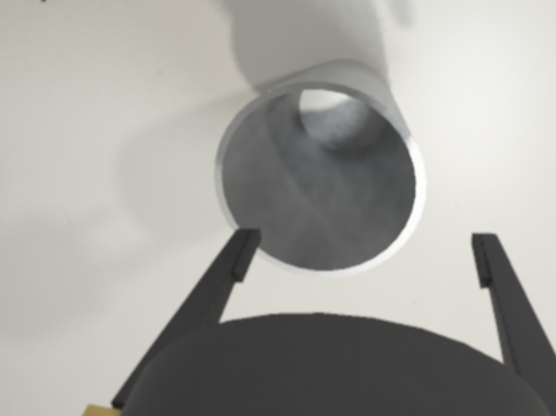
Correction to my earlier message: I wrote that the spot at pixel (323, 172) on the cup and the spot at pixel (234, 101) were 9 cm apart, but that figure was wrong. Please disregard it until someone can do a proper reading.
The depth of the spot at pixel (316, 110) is 28 cm.
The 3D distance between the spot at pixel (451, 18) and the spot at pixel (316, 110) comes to 9 cm.
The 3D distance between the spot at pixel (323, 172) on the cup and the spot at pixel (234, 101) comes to 7 cm.
